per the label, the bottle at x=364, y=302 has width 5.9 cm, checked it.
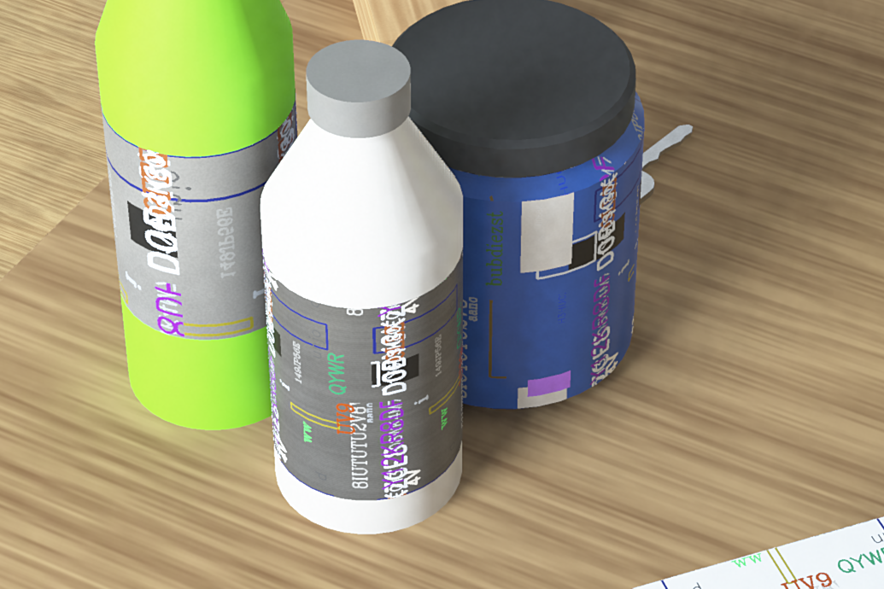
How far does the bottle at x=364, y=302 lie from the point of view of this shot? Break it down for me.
True span = 5.9 cm, as given
Edges: (265, 286), (462, 286)
Apparent span = 462 − 265 = 197 px
Focal length ≈ 2810 px
Depth = focal length × true span / apparent span = 2810 × 5.9 / 197 = 84.2 cm
